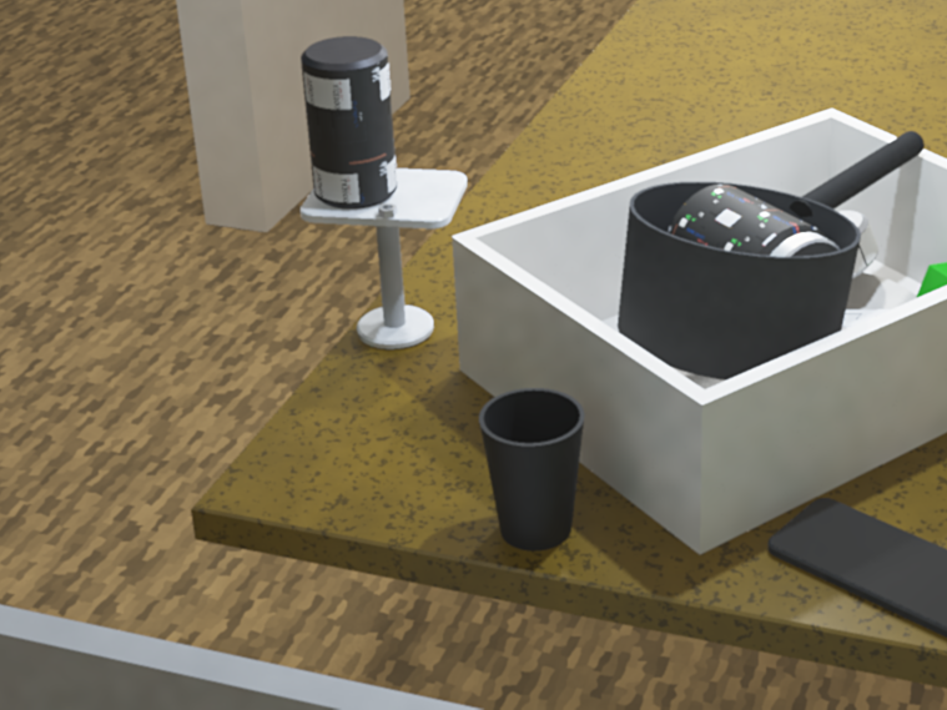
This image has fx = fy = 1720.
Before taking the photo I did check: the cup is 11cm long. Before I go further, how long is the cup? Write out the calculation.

Real span: about 11.0 cm (as stated)
There's nothing to calculate: the length is 11.0 cm.
